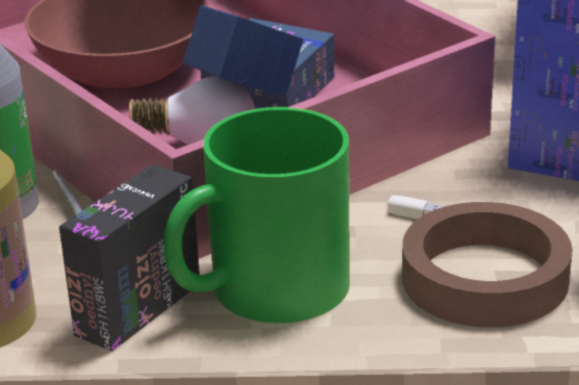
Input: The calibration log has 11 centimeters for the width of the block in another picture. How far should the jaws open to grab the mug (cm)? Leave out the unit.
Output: 10
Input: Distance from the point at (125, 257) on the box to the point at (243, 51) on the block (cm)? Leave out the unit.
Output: 20
